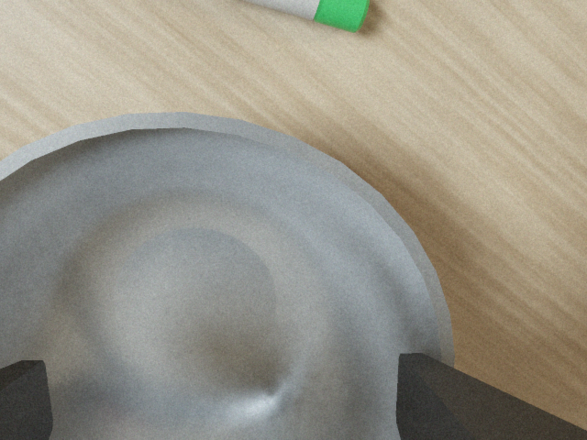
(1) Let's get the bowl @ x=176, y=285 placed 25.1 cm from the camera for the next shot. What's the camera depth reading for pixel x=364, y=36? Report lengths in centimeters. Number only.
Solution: 14.9
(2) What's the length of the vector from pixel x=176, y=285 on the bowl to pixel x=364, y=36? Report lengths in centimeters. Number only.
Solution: 8.6
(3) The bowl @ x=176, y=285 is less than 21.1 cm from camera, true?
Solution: yes
